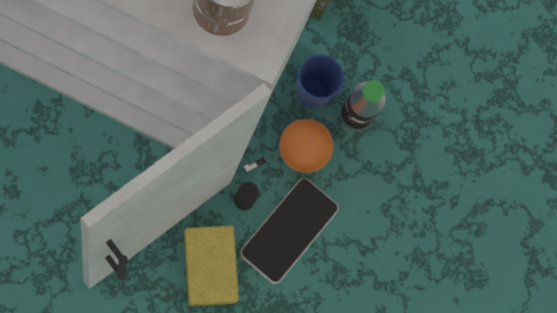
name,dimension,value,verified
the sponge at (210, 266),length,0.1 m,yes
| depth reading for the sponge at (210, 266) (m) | 2 |
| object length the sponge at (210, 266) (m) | 0.1 |
